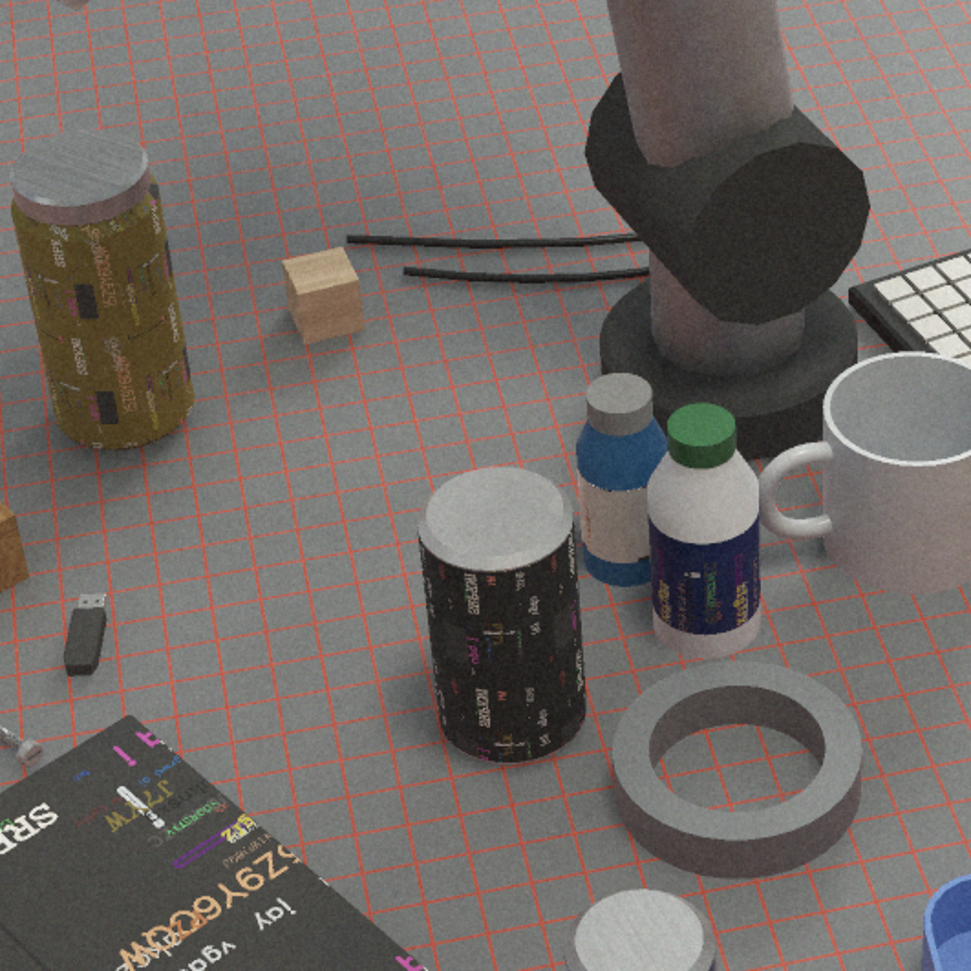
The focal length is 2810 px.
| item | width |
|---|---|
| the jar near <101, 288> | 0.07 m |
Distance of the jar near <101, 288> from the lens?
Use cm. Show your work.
Physical span = 7.0 cm (from the question)
Edges: (32, 301), (173, 277)
Span in pixels = sqrt((173 - 32)**2 + (301 - 277)**2) = 143 px
Distance = focal length * physical span / span in pixels = 2810 * 7.0 / 143 = 137.6 cm
